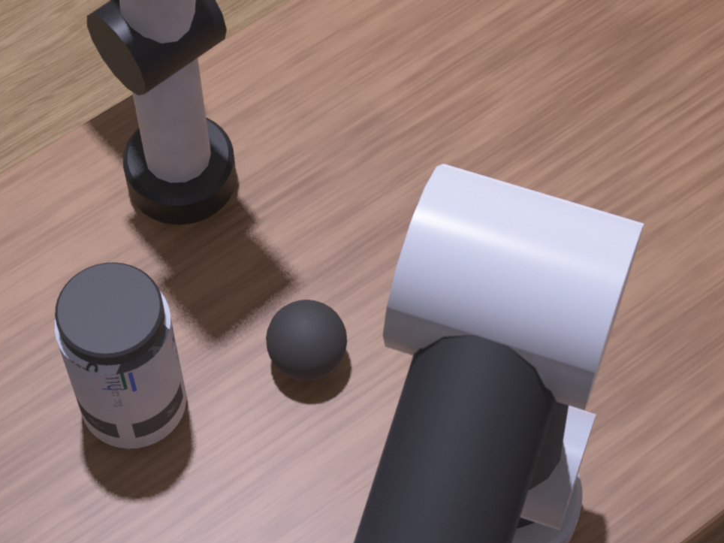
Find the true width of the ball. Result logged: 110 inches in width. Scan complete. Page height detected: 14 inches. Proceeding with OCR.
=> 110 inches can't be right. It looks like about 2.2 inches.
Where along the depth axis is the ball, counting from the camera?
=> Roughly 46.3 inches.
